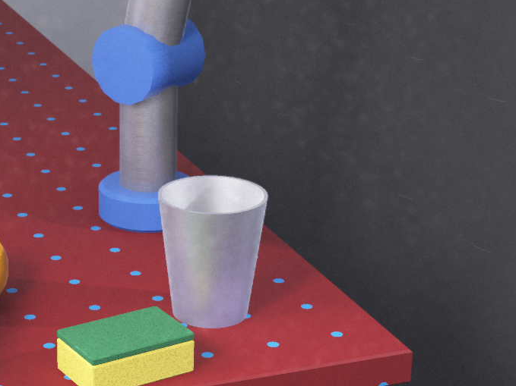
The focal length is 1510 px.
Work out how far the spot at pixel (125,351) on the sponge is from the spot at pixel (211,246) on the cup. 0.129 m
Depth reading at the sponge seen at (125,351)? 1.127 m
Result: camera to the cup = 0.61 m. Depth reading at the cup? 0.61 m
